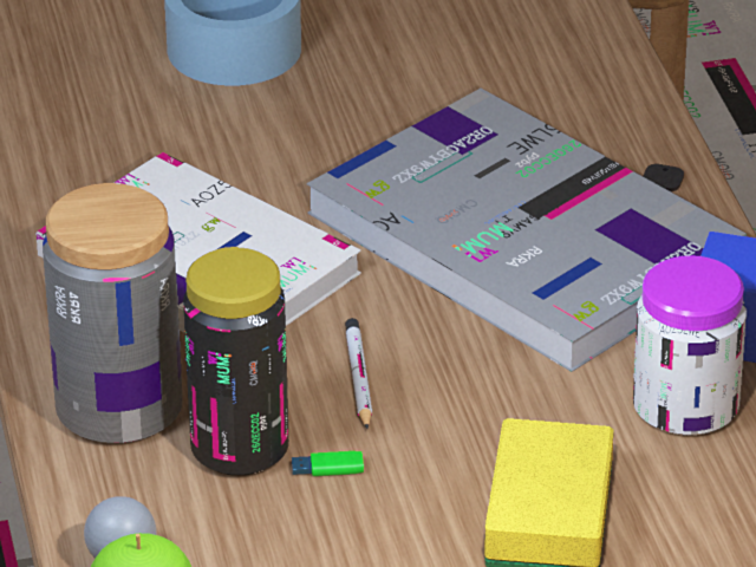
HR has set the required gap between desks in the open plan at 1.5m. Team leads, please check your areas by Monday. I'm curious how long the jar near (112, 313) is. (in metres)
About 0.16m.
